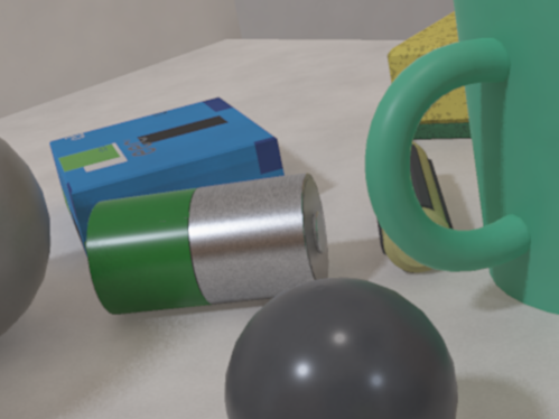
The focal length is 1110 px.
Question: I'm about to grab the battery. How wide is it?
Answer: 3.2 cm

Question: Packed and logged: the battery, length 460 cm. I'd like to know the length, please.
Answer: About 6.5 cm, going by the photo. Is 460 cm a typo?

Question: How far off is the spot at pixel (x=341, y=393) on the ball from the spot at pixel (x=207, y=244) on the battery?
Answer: 11.4 cm

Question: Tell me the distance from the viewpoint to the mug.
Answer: 26 cm

